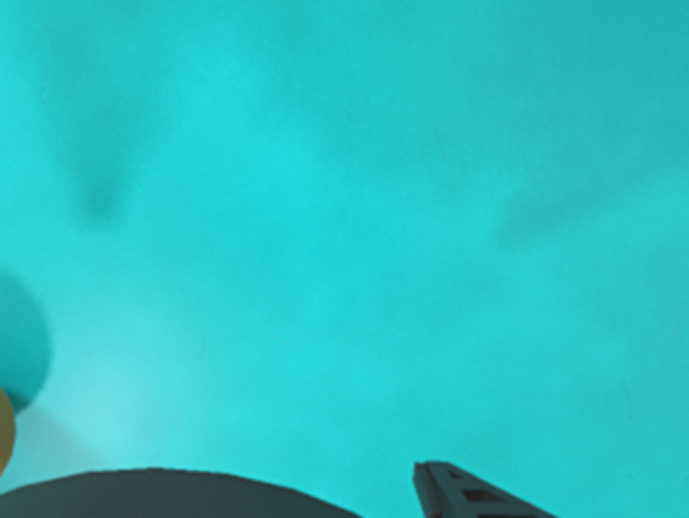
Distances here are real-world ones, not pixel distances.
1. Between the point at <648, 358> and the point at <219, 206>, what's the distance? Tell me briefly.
~11.3 cm
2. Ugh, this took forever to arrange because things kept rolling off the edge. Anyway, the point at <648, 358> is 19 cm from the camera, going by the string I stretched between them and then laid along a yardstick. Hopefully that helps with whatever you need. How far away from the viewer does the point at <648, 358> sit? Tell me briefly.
19 cm from the camera.
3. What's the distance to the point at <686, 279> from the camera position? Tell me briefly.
Depth: 18.2 cm.
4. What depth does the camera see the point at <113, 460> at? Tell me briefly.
19 cm from the camera.
